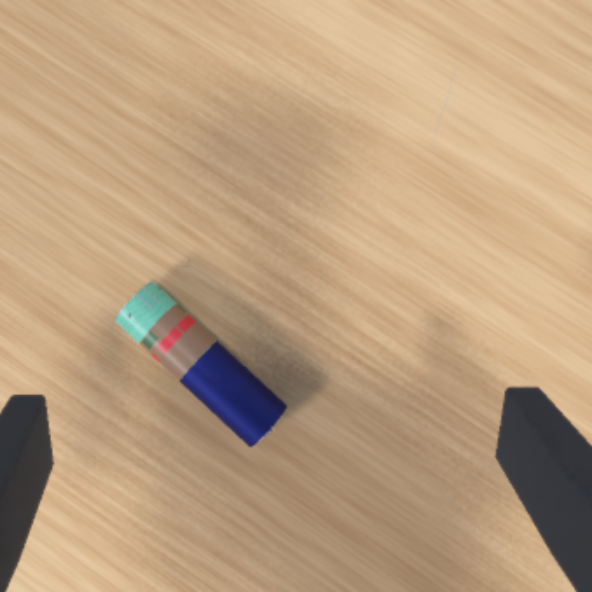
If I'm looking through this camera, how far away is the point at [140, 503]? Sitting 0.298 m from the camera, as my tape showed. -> Using the given value, 0.298 m.
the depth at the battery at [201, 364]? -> It's 0.262 m away.
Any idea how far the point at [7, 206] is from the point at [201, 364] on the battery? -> 0.105 m
